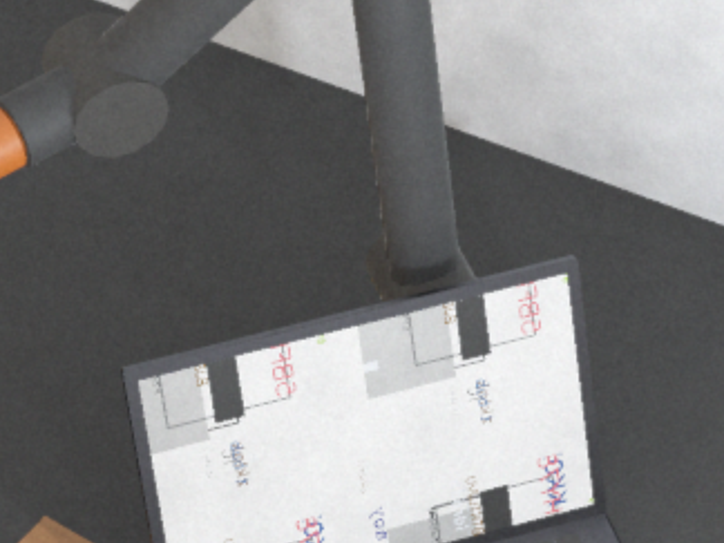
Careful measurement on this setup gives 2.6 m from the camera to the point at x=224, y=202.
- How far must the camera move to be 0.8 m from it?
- 1.8 m
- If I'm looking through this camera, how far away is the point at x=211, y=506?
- 2.29 m
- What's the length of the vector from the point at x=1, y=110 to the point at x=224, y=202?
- 0.44 m
